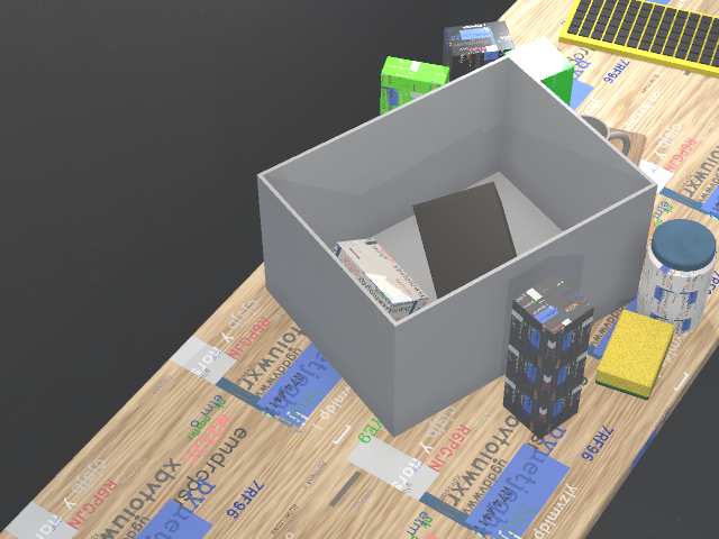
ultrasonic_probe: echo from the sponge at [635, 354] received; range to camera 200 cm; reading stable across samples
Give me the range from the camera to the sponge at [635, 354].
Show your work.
Depth = 200.0 cm (from the question)
Answer: 200.0 cm
